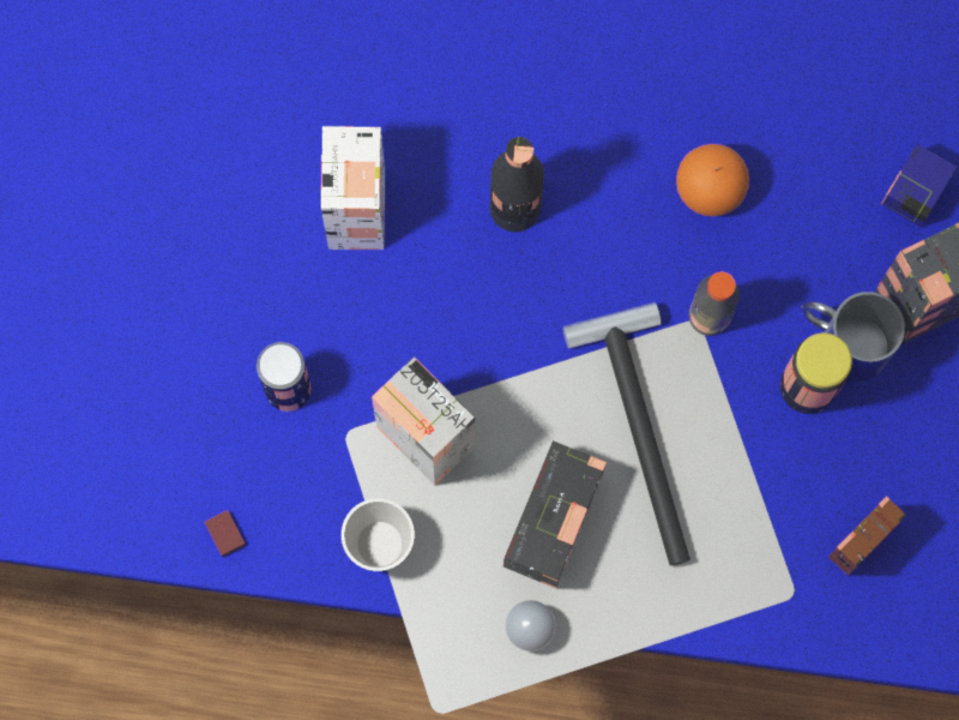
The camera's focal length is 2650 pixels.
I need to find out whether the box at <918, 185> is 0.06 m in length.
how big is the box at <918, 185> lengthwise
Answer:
roughly 0.08 m
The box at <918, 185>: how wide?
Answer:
roughly 0.05 m
